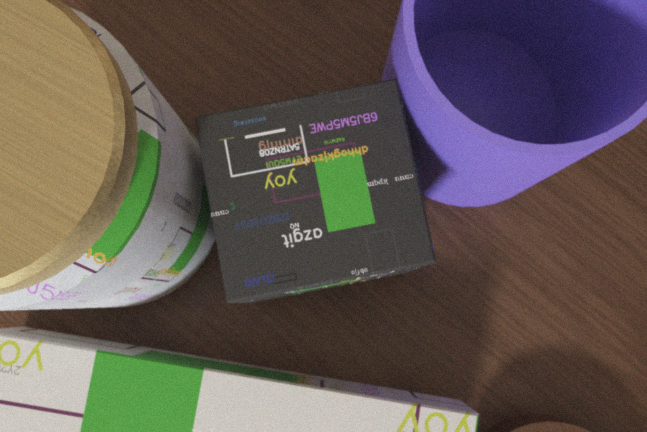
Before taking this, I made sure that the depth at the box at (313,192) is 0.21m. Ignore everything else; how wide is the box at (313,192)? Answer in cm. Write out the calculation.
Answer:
Depth = 21.0 cm (from the question)
Endpoints: (211, 212), (417, 172)
Size in the image = sqrt((417 - 211)**2 + (212 - 172)**2) = 210 px
Focal length ~ 690 px
True size = depth * size in the image / focal length = 21.0 * 210 / 690 = 6.4 cm
